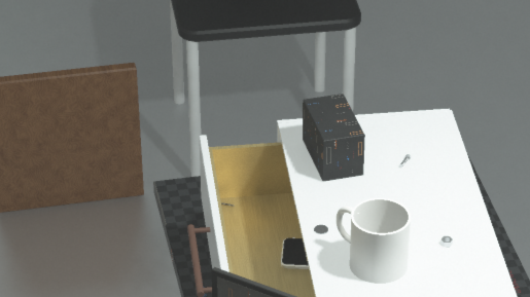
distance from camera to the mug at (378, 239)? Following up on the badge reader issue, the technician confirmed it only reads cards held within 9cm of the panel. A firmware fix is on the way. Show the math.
Actual size ≈ 9.1 cm
Endpoints: (347, 240), (409, 240)
Size in the image = 409 - 347 = 62 px
Focal length ≈ 1810 px
Depth = focal length * actual size / size in the image = 1810 * 9.1 / 62 = 265.7 cm
